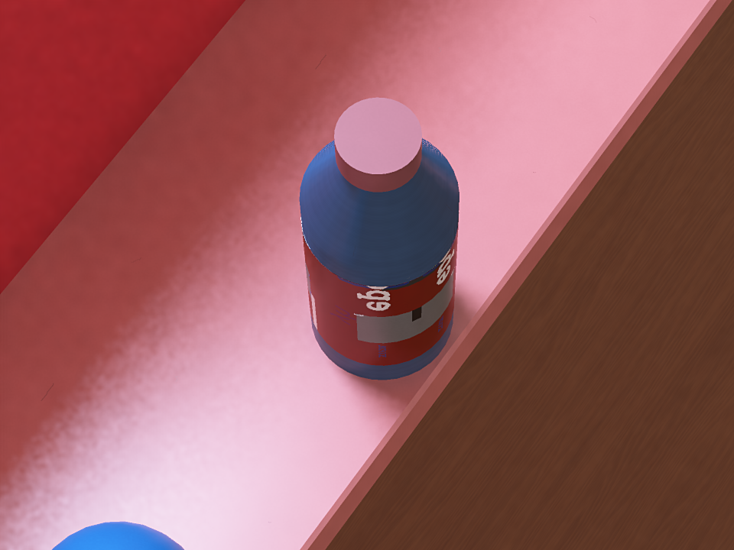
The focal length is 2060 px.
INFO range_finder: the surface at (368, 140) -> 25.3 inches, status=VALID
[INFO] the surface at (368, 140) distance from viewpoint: 25.3 inches
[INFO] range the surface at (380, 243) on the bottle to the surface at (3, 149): 5.6 inches
